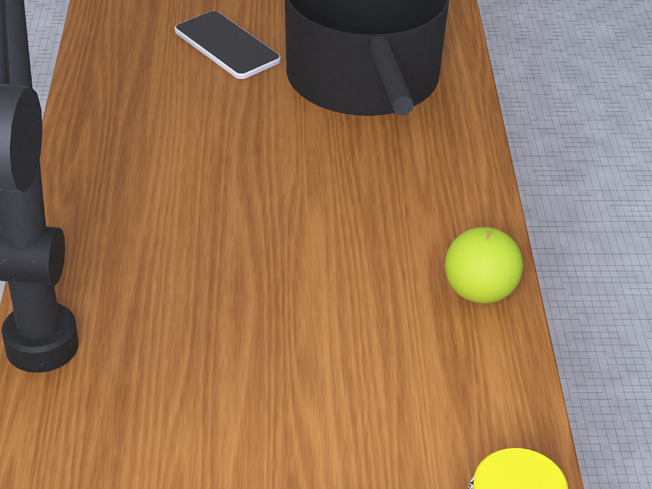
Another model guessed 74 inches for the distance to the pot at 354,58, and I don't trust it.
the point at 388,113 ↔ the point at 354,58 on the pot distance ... 3.7 inches.
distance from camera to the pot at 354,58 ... 58.8 inches.
